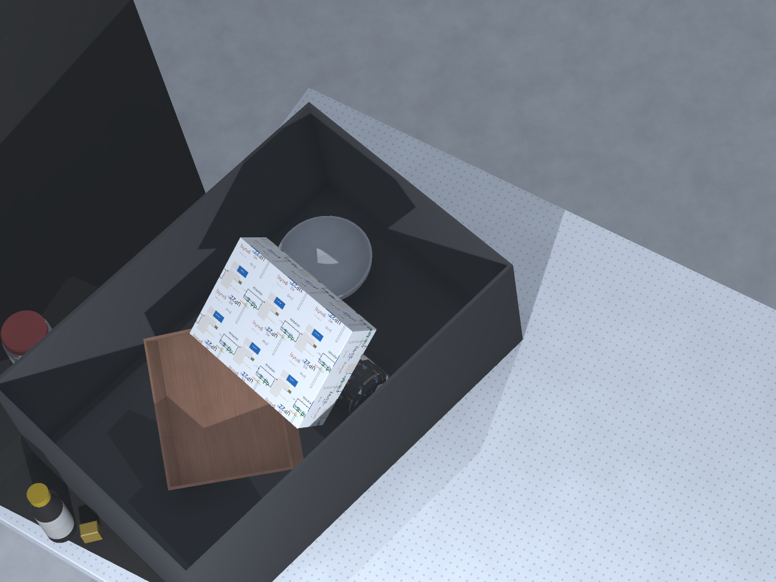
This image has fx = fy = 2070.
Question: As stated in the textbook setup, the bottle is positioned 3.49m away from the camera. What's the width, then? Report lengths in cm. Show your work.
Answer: Depth ≈ 349.0 cm (your figure)
Endpoints: (37, 521), (63, 503)
Size in pixels = √((63 - 37)² + (521 - 503)²) = 32 px
Physical size = depth × size in pixels / focal length = 349.0 × 32 / 2070 = 5.4 cm
